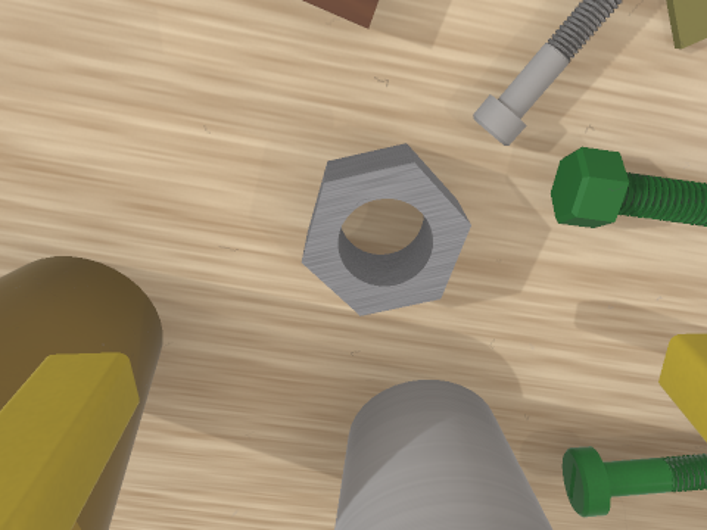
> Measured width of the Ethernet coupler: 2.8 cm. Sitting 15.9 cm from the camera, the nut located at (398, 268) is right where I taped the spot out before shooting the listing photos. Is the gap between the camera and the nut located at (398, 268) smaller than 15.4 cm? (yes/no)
No.
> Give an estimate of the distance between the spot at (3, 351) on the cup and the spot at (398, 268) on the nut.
9.8 cm
